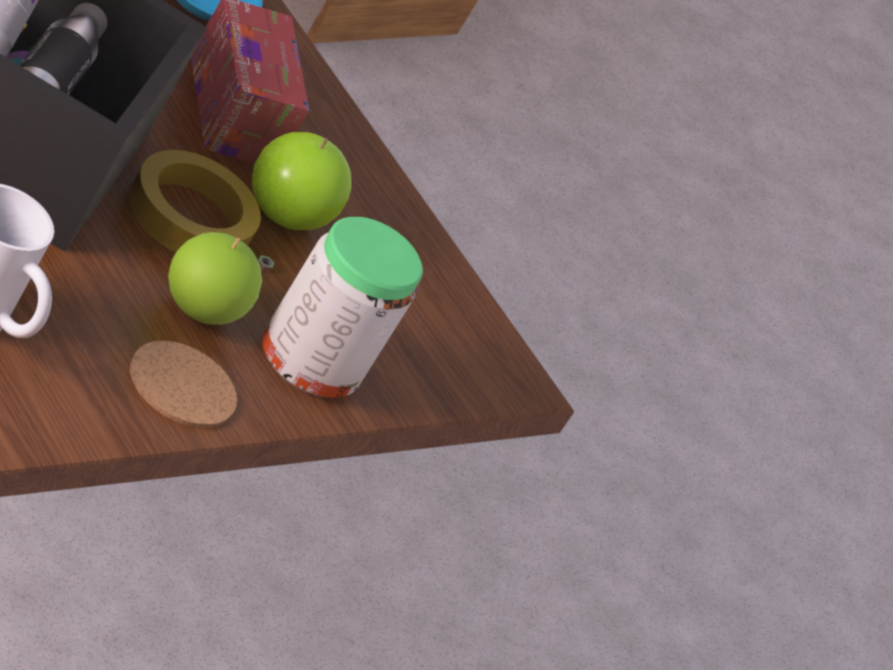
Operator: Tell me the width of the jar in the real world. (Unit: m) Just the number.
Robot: 0.09
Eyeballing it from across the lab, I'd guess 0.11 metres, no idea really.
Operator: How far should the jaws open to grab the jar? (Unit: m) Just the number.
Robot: 0.09
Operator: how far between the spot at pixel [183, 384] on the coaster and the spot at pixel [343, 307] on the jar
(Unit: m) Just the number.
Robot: 0.14
